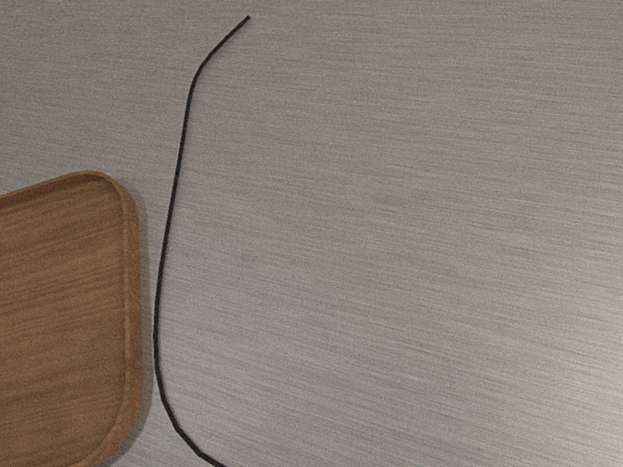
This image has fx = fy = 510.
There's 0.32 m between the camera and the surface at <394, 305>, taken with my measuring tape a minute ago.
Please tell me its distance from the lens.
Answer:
0.32 m
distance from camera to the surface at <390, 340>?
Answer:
roughly 0.313 m
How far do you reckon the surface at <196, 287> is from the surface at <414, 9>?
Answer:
roughly 0.275 m
